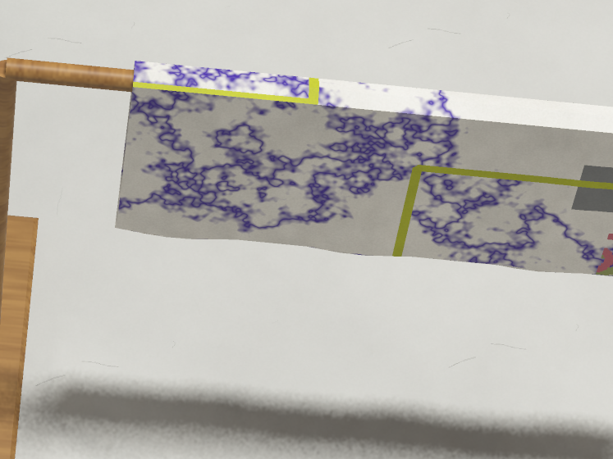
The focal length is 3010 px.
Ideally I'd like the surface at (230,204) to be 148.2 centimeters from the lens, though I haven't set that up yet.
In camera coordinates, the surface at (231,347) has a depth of 127.9 centimeters.
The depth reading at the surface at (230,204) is 113.6 centimeters.
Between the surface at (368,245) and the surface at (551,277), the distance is 19 centimeters.
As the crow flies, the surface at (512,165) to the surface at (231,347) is 21.1 centimeters.
